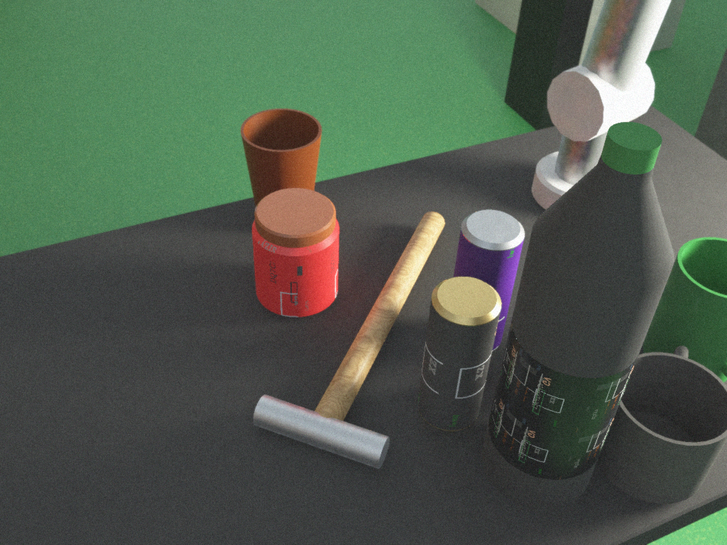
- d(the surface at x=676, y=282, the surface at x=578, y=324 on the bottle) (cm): 23.5
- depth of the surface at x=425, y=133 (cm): 230.9
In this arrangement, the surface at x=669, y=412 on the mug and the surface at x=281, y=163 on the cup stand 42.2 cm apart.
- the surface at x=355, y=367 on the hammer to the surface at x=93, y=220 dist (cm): 142.7
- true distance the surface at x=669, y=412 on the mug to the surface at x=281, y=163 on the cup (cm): 42.2
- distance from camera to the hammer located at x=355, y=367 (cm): 69.9
